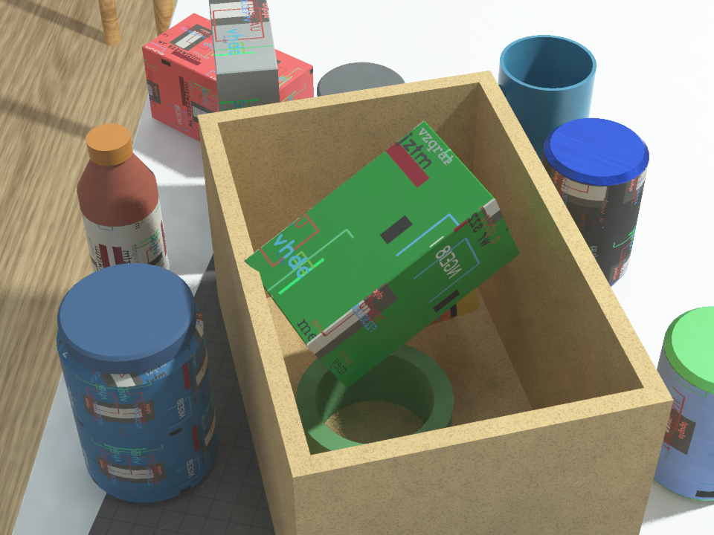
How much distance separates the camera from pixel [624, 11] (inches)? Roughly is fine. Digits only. 49
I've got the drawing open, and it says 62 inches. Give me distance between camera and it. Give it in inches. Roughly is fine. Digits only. 62
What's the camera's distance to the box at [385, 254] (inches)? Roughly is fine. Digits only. 36
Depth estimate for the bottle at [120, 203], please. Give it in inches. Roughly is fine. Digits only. 44
